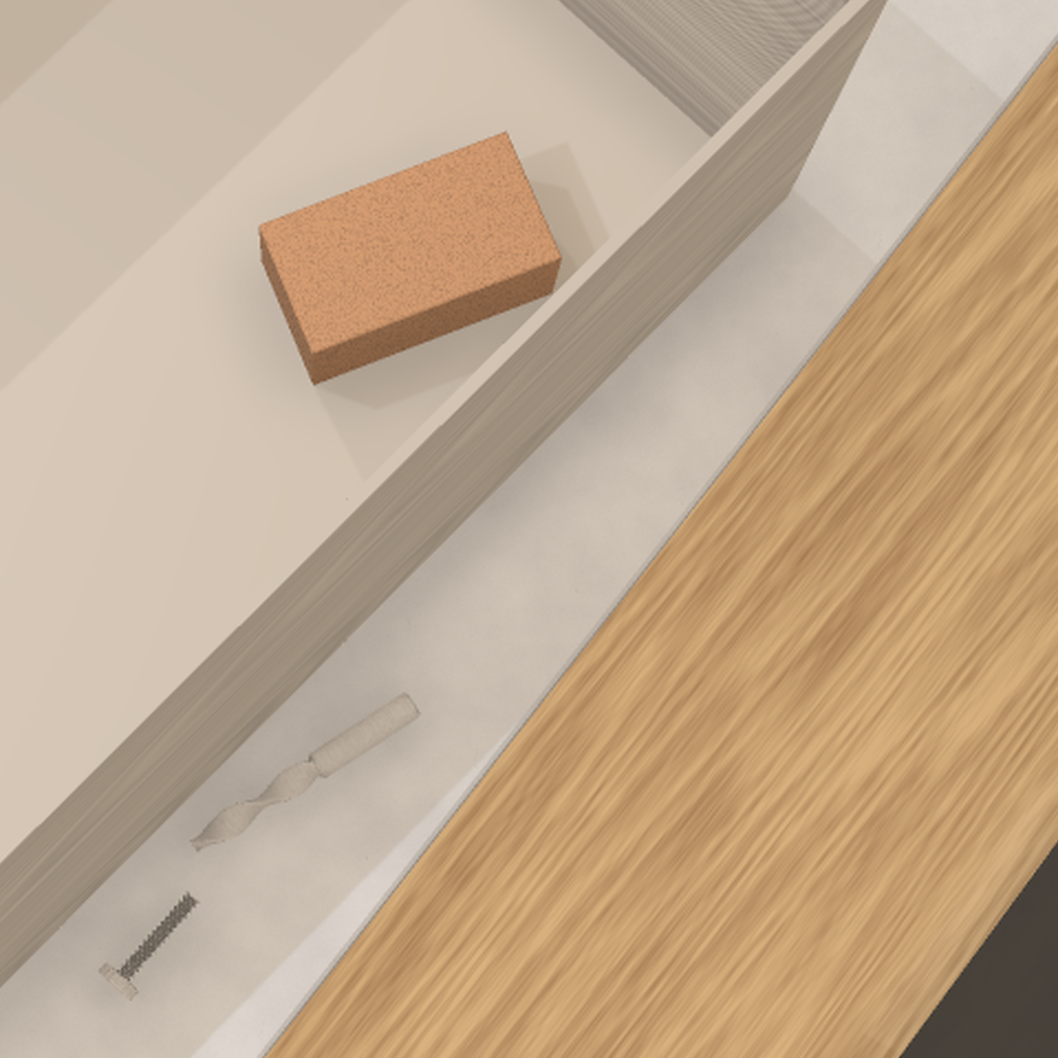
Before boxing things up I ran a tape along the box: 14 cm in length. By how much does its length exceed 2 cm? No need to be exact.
12 cm
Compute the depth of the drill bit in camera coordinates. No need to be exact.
114 cm
